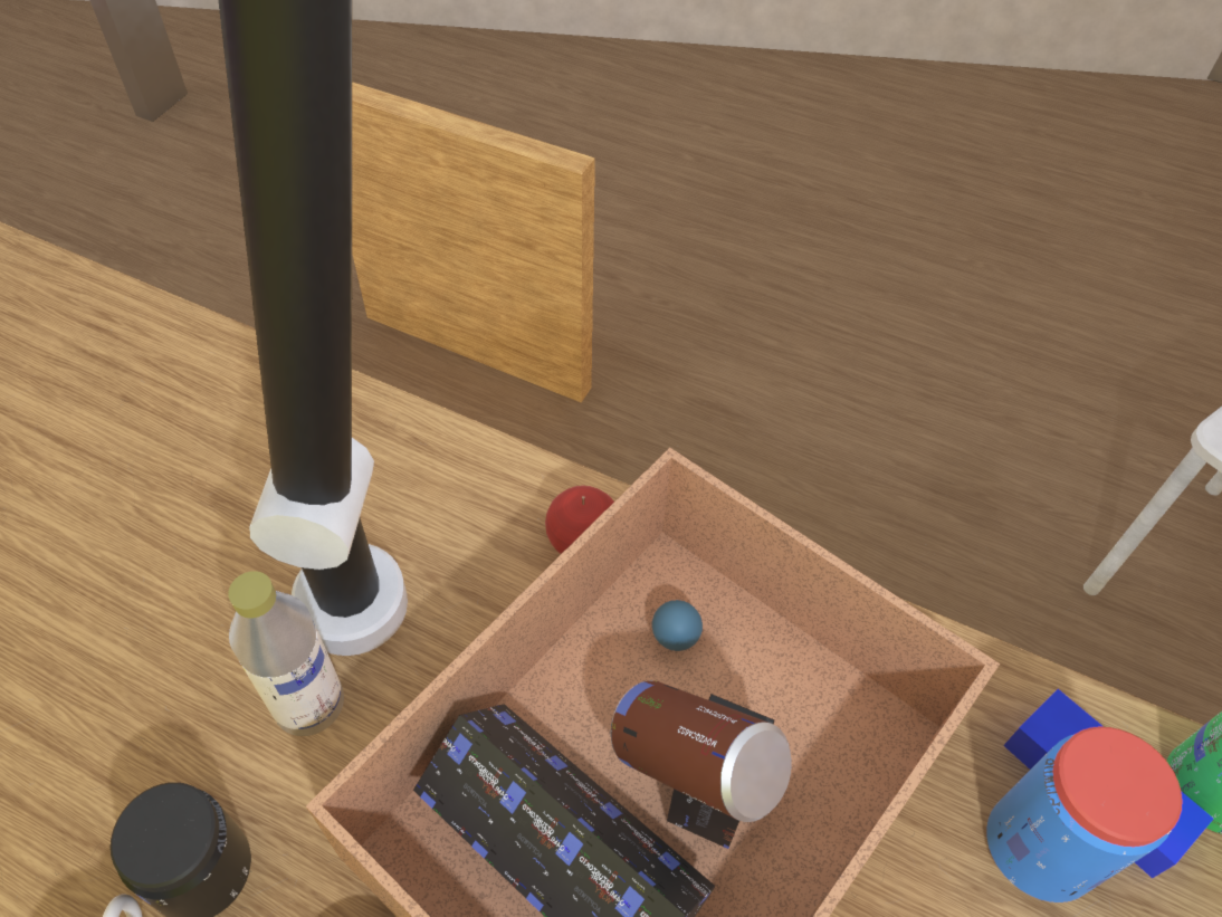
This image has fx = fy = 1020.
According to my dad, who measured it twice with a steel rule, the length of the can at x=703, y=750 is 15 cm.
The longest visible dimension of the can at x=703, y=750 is 15 cm.
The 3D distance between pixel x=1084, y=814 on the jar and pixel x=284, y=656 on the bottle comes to 63 cm.
